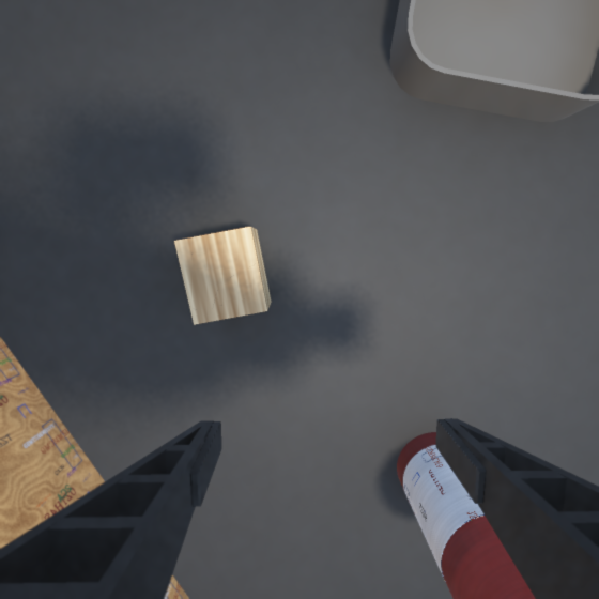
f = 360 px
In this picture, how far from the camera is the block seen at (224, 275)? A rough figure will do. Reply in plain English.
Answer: The distance from the camera to the block seen at (224, 275) is 20 cm.
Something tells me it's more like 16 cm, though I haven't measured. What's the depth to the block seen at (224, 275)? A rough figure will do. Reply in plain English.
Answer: The z-distance from the camera to the block seen at (224, 275) is 20 cm.
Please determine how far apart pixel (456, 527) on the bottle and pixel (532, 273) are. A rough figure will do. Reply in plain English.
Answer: The vector from pixel (456, 527) on the bottle to pixel (532, 273) has a length of 16 cm.
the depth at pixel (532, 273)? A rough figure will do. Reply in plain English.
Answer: The camera is separated from pixel (532, 273) by 23 cm.
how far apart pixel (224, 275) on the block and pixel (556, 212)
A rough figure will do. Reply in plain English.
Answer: Between pixel (224, 275) on the block and pixel (556, 212), the distance is 21 cm.
